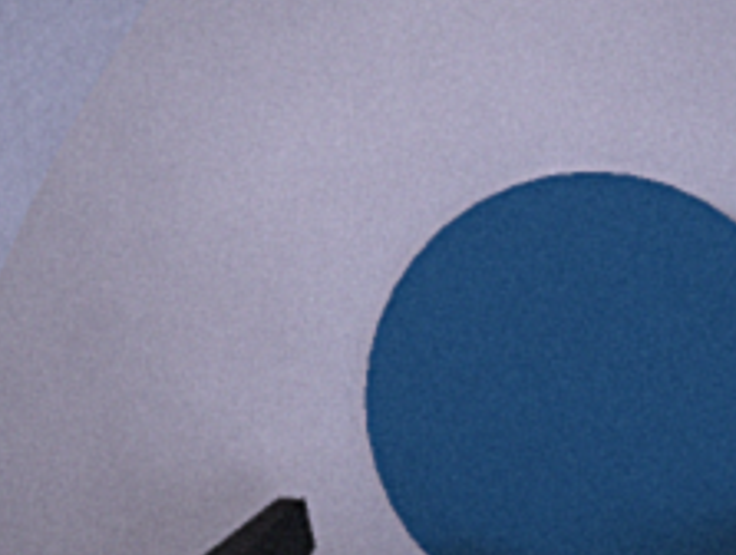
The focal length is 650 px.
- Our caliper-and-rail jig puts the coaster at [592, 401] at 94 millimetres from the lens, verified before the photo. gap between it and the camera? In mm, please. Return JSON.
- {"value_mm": 94}
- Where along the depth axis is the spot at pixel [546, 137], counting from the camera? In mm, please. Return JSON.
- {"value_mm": 105}
